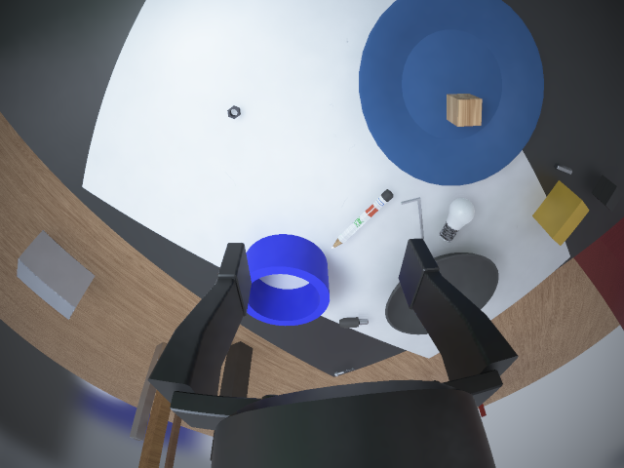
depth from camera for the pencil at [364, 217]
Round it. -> 11 inches.
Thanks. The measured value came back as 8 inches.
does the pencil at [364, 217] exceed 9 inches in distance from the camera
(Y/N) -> N.
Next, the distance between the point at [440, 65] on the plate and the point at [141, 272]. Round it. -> 45 inches.
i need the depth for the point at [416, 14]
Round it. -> 5 inches.
